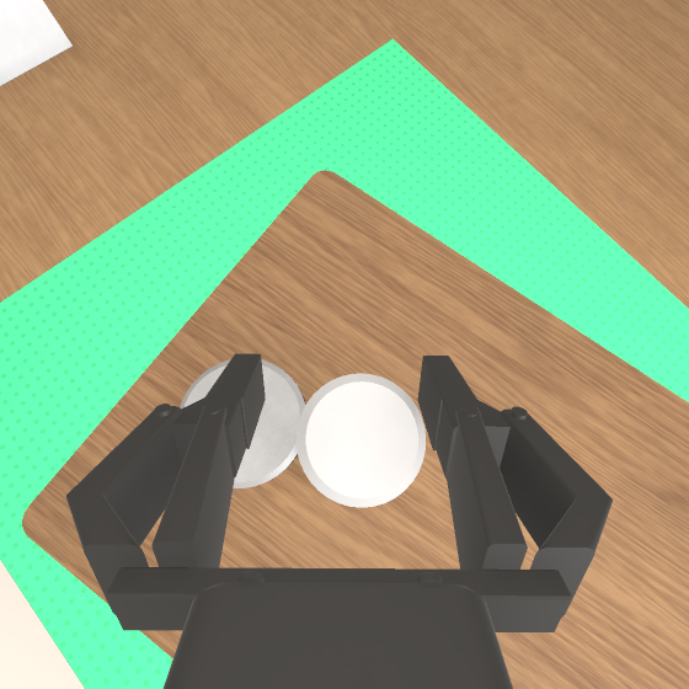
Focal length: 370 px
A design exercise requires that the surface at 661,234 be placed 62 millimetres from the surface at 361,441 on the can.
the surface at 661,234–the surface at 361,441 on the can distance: 1602 millimetres.
